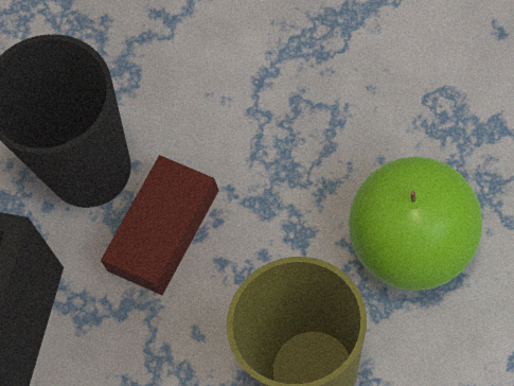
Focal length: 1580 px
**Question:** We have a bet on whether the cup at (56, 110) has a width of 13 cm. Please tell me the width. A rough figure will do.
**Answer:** Around 6 cm across.

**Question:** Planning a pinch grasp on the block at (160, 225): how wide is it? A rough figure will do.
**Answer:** Just about 4 cm.

